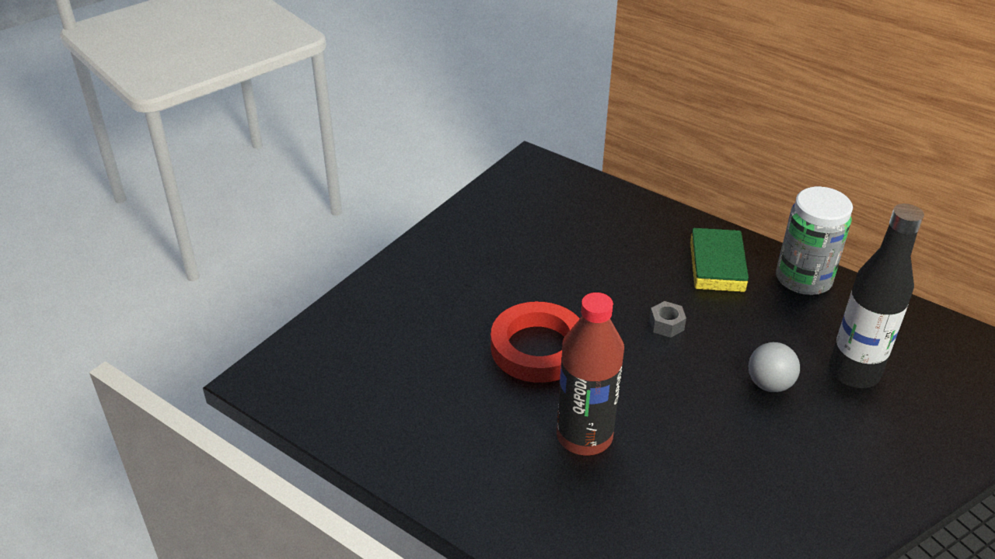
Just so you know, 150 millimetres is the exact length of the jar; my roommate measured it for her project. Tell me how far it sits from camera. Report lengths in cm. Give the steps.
Real size ≈ 15.0 cm (your figure)
Opposite edges: (798, 293), (829, 188)
Size in the image = √((829 − 798)² + (293 − 188)²) = 109 px
Focal length ≈ 1000 px
Distance from the camera = focal length × real size ÷ size in the image = 1000 × 15.0 ÷ 109 = 137.6 cm
